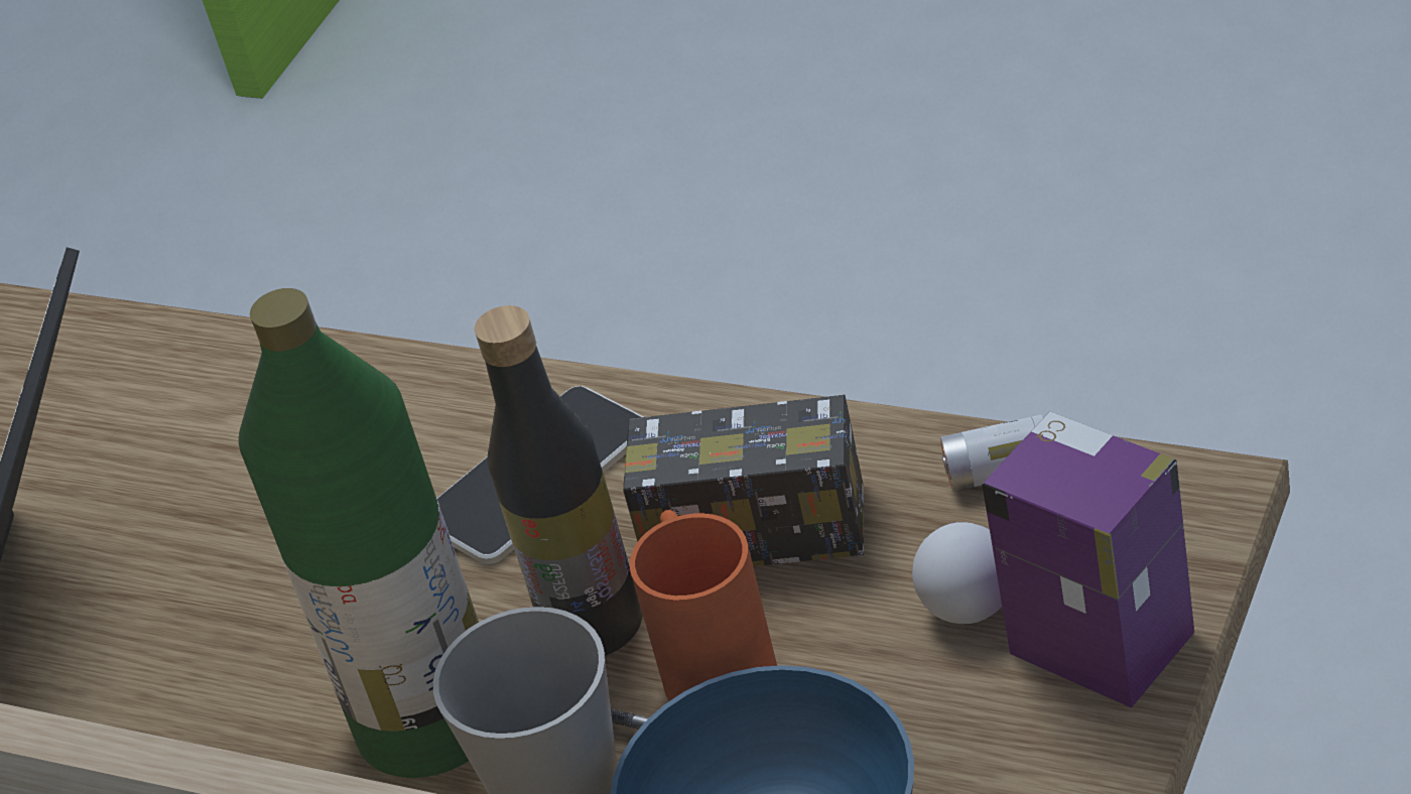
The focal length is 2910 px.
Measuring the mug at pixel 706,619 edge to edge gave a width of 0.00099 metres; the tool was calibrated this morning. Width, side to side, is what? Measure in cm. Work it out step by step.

0.00099 metres can't be right, so I'll go by the picture.
Depth ≈ 157.5 cm
Endpoints: (642, 613), (756, 580)
Span in the image = √((756 − 642)² + (613 − 580)²) = 119 px
Actual span = depth × span in the image / focal length = 157.5 × 119 / 2910 = 6.4 cm
